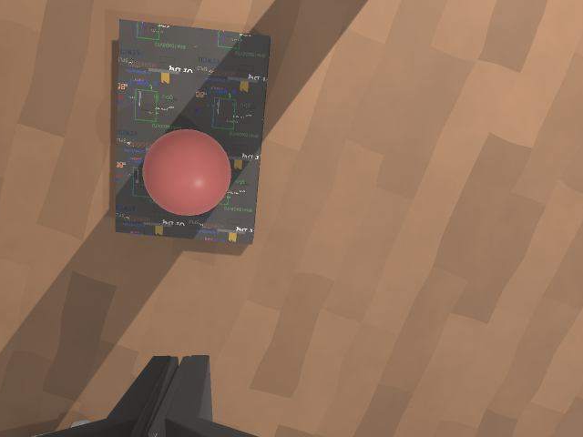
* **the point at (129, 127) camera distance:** 368 millimetres.
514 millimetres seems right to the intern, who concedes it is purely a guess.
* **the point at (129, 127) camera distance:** 368 millimetres.
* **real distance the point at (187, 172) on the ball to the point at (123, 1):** 168 millimetres.
